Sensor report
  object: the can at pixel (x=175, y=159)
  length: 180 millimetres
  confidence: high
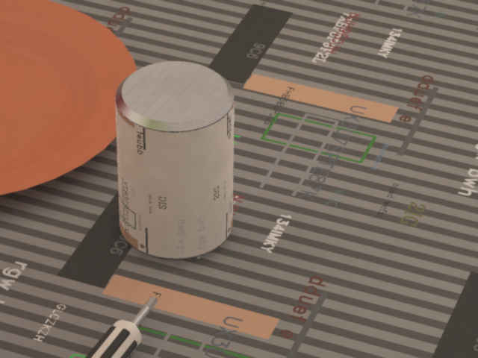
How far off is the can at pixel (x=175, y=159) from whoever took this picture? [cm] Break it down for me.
Physical size ~ 18.0 cm (given)
Endpoints: (174, 61), (174, 259)
Size in the image = 259 - 61 = 198 px
Focal length ~ 1850 px
Distance = focal length * physical size / size in the image = 1850 * 18.0 / 198 = 168.2 cm
